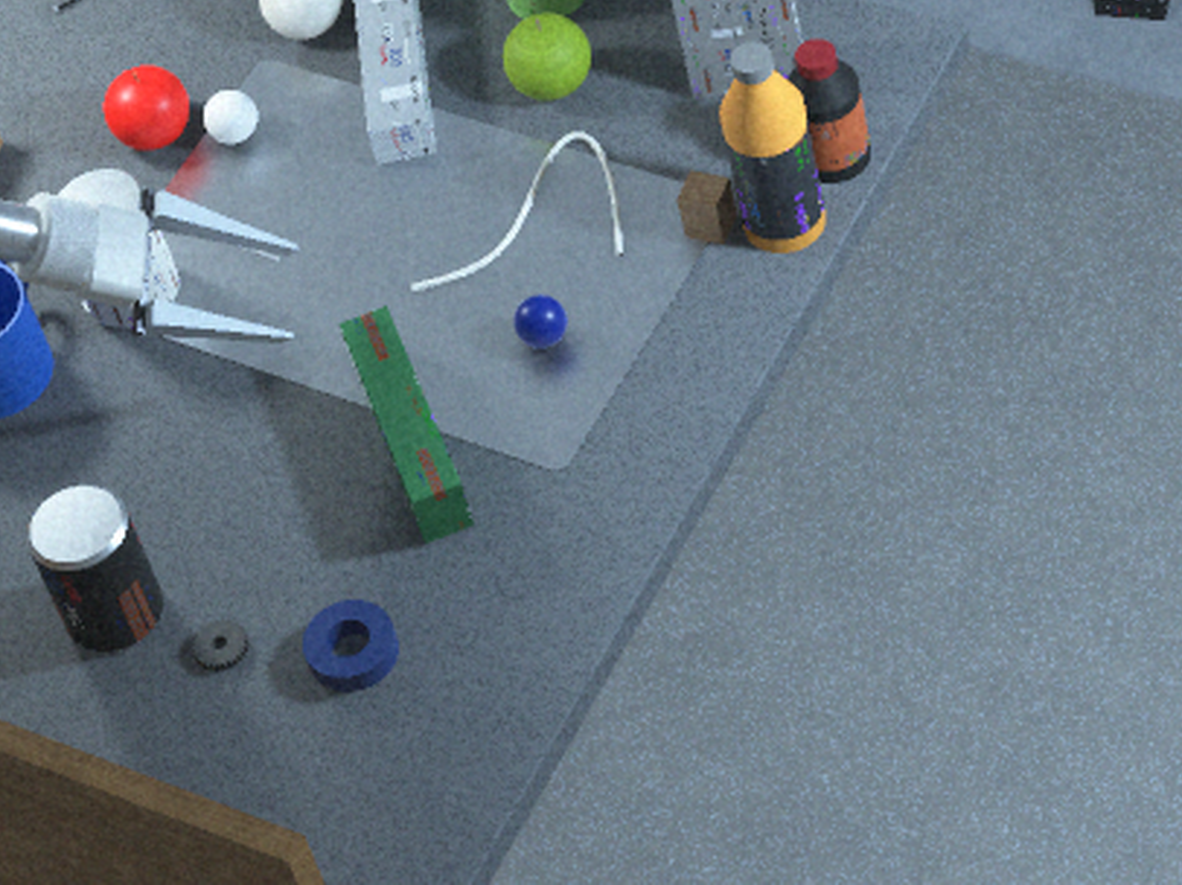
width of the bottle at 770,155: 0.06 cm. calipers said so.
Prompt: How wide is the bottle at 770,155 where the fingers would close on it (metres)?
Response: Roughly 0.06 m. The 0.06 cm figure must have the wrong number or unit.

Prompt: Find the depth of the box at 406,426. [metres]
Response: 2.87 m

